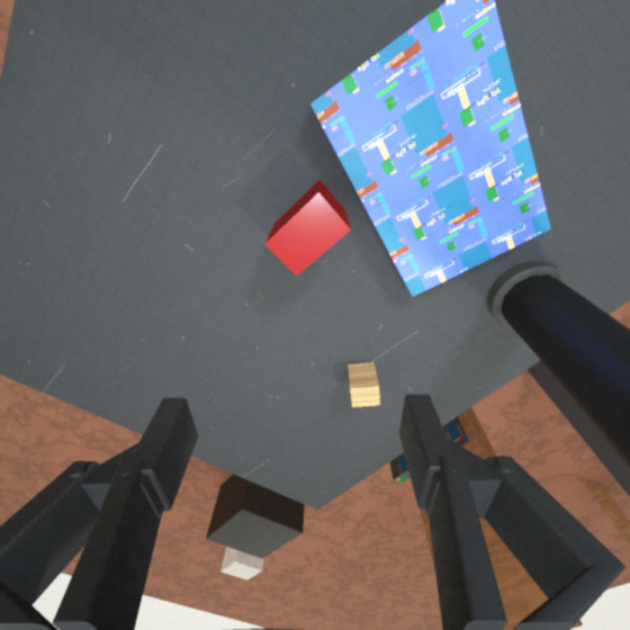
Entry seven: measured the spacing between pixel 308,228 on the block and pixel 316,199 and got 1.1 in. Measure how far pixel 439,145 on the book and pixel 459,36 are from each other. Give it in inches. 3.1 in.
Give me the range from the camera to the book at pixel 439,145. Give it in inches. 12 in.
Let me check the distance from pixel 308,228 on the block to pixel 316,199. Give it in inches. 1.1 in.
